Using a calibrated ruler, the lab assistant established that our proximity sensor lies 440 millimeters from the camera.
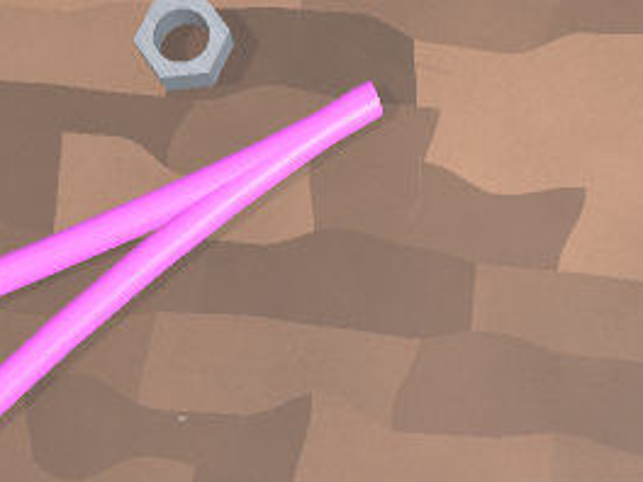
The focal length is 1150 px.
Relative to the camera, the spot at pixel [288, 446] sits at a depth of 212 millimeters.
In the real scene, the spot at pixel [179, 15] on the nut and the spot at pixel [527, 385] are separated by 96 millimeters, point to point.
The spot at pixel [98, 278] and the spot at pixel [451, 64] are 79 millimeters apart.
